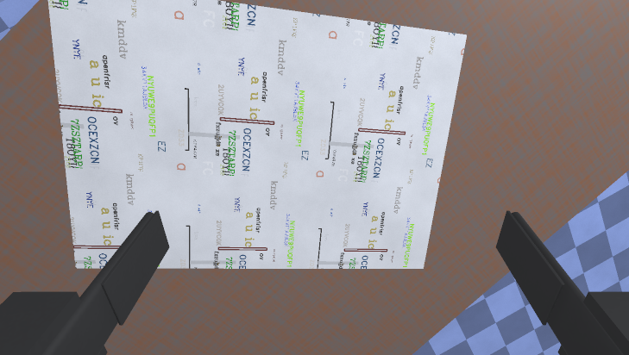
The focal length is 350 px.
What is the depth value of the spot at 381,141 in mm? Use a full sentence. Measured from the camera, the spot at 381,141 is 290 millimetres away.
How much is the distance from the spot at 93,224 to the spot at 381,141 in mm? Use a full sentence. The 3D distance between the spot at 93,224 and the spot at 381,141 comes to 237 millimetres.
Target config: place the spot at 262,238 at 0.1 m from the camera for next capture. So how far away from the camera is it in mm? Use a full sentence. The distance from the camera to the spot at 262,238 is 302 millimetres.
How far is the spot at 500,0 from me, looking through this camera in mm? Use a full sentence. In camera coordinates, the spot at 500,0 has a depth of 270 millimetres.
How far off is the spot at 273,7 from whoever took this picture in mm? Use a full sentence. Relative to the camera, the spot at 273,7 sits at a depth of 254 millimetres.
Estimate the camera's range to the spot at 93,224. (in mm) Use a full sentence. Relative to the camera, the spot at 93,224 sits at a depth of 282 millimetres.
